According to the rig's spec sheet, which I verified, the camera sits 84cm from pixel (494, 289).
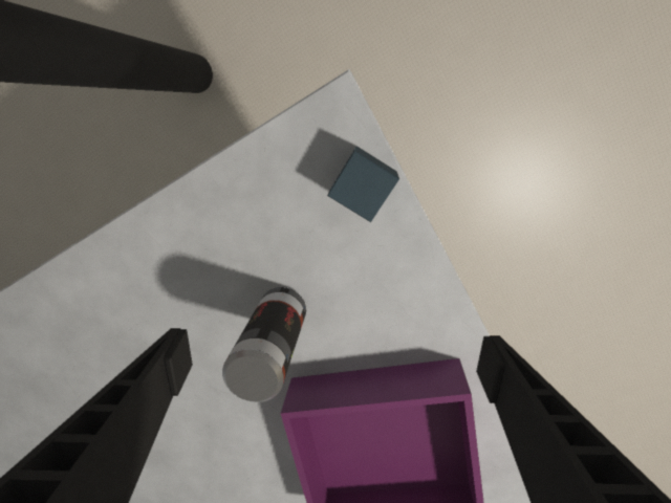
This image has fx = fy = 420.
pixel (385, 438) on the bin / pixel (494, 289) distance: 53.8cm.
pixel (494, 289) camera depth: 84cm.
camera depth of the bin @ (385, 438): 38.5cm.
